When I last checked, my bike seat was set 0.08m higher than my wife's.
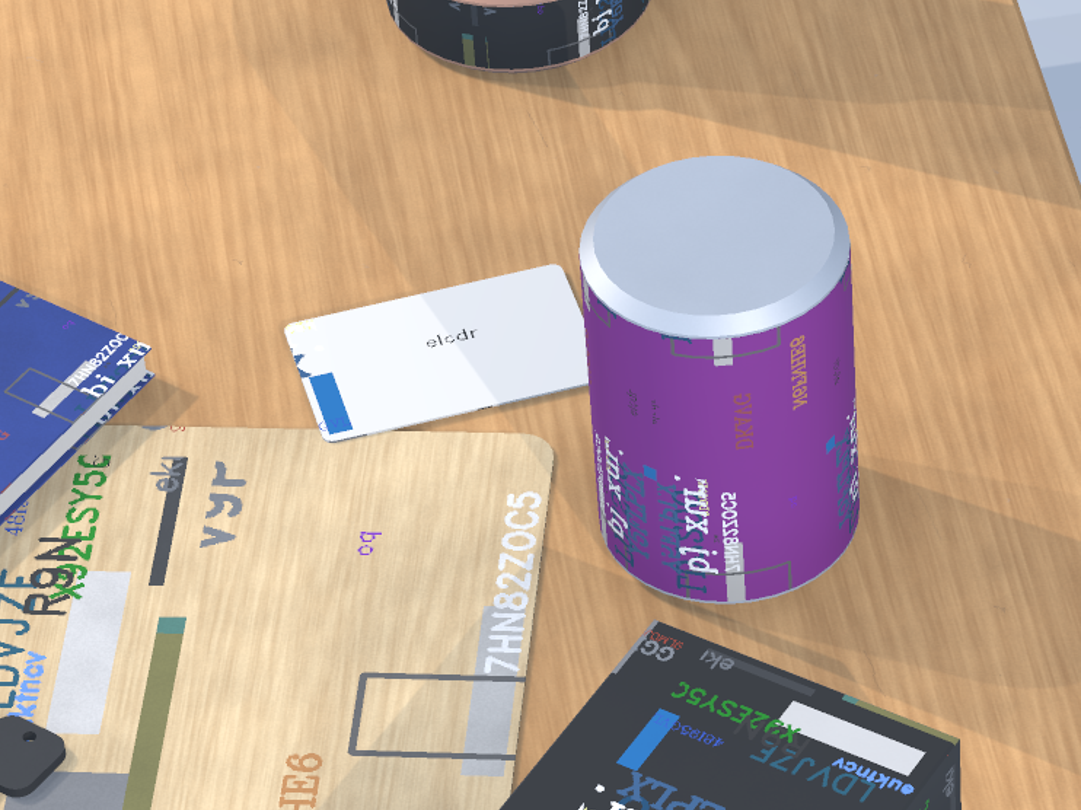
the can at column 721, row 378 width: 0.07m.
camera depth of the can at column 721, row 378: 1.63m.
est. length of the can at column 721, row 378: 0.13m.
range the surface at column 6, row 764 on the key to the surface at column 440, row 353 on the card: 0.2m.
